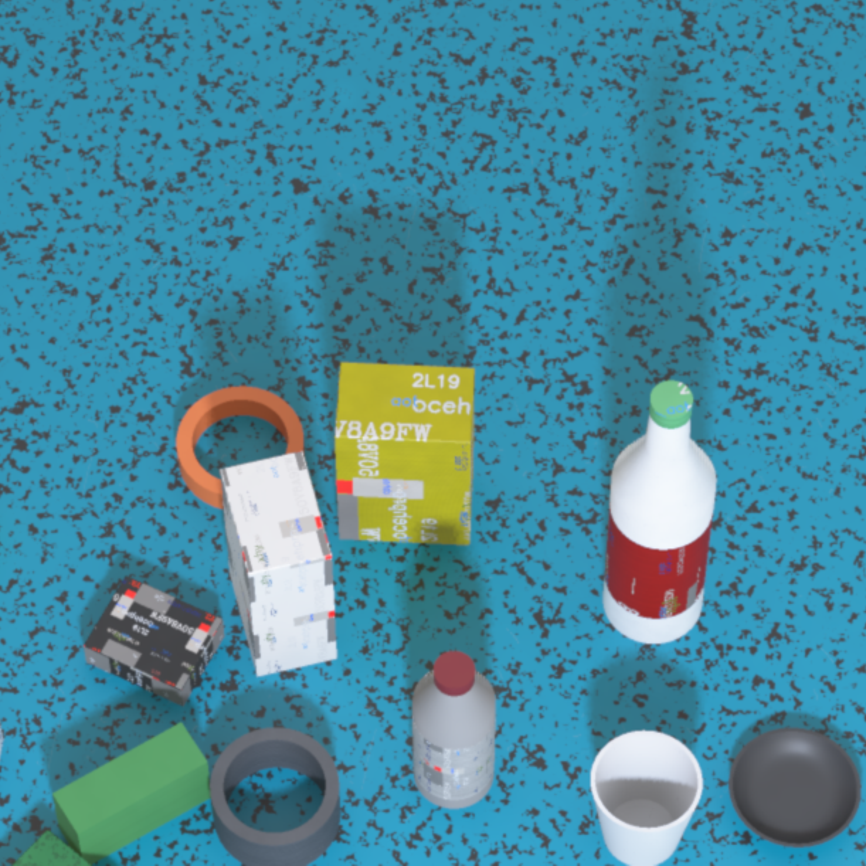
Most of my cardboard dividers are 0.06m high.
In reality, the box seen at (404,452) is 0.1m wide.
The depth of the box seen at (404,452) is 2.98m.
